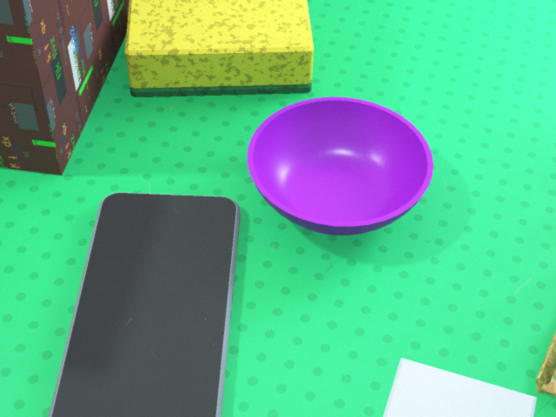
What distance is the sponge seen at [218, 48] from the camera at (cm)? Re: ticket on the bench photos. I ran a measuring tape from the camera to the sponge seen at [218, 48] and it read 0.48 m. 48 cm
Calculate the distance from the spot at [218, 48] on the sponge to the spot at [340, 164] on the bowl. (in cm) 9.1 cm
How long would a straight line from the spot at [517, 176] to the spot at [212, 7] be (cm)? 19.1 cm
